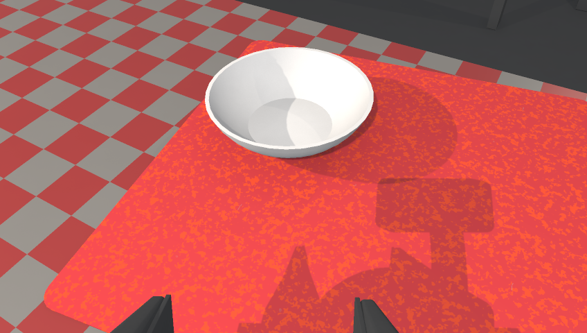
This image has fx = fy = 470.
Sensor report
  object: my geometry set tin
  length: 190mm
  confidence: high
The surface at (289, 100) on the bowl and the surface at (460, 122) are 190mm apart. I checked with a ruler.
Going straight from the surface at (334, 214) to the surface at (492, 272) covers 138mm.
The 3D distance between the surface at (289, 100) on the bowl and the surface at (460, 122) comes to 190mm.
